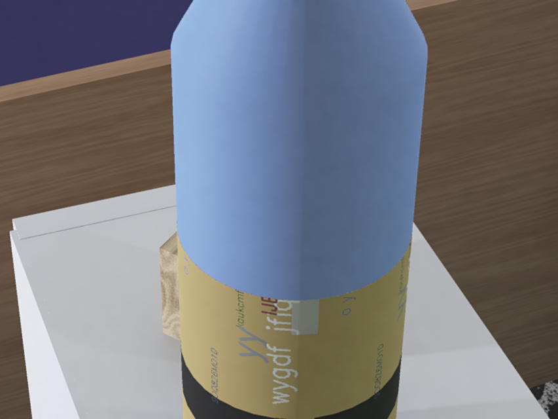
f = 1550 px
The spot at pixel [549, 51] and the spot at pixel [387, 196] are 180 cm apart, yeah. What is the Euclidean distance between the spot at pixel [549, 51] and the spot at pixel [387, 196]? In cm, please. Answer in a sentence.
I get 180 cm.

